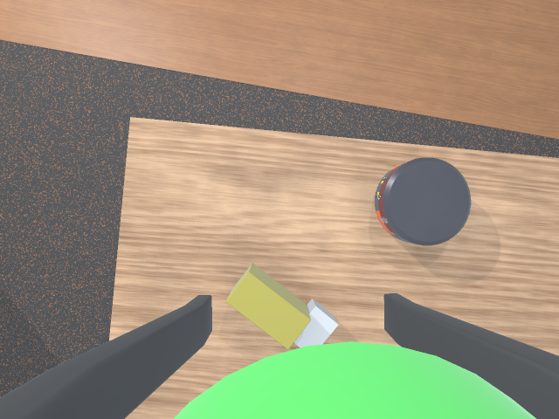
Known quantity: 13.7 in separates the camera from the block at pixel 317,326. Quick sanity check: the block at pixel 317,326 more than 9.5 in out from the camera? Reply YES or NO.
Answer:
YES.
